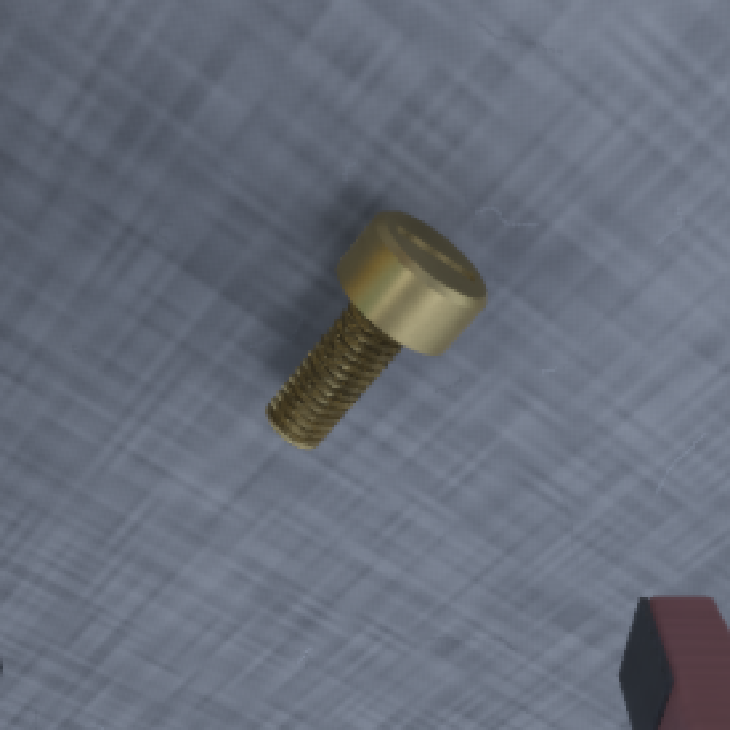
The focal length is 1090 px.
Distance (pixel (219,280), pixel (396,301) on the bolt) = 3.7 centimeters
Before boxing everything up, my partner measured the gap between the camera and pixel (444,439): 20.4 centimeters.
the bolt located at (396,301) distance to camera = 16.3 centimeters
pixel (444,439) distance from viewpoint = 20.4 centimeters
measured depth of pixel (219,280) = 18.4 centimeters
